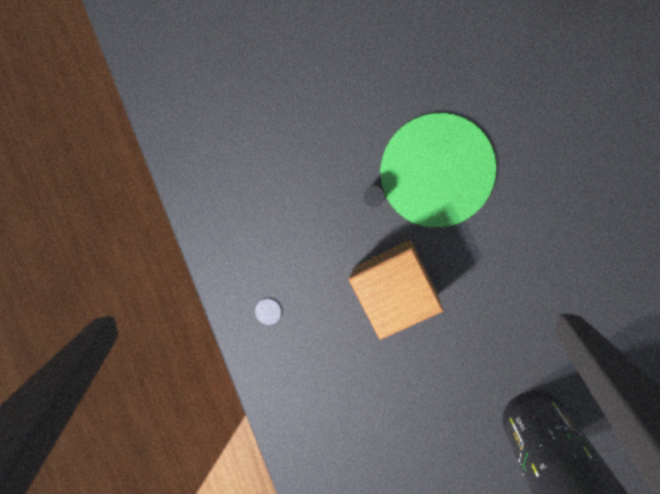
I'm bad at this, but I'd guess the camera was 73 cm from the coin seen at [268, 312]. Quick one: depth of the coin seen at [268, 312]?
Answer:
roughly 43 cm
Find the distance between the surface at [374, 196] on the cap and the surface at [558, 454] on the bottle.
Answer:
roughly 22 cm
